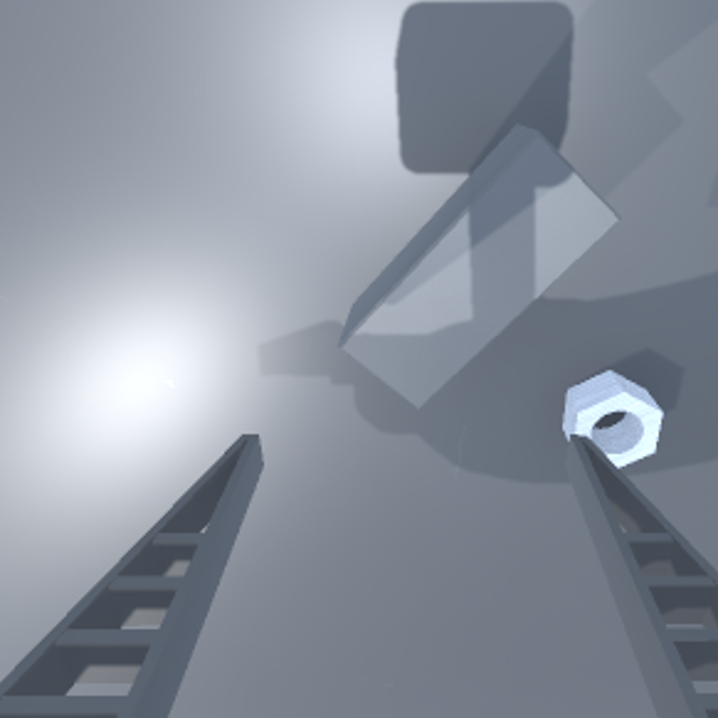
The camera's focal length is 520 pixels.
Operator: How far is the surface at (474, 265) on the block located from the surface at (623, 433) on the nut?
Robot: 8.7 cm
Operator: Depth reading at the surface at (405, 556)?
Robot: 20.6 cm
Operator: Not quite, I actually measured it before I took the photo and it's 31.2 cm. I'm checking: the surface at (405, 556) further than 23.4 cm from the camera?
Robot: Yep
